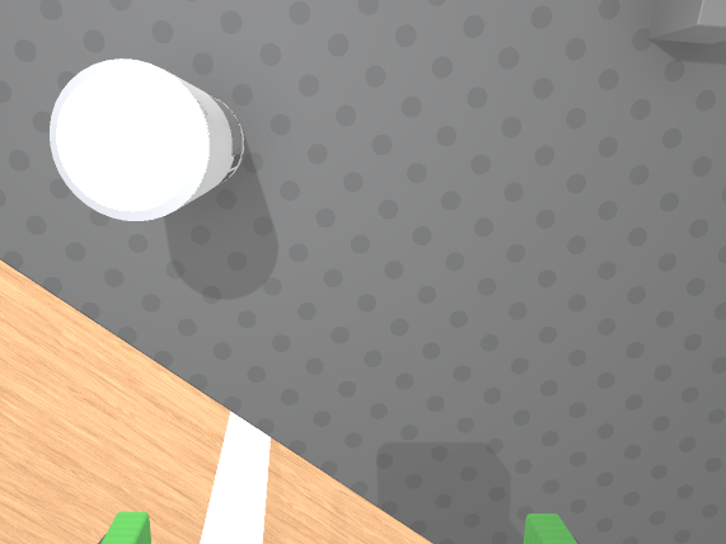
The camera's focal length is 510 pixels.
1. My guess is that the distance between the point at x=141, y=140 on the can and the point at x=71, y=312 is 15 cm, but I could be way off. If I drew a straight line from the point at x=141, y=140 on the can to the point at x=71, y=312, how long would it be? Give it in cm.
108.3 centimetres
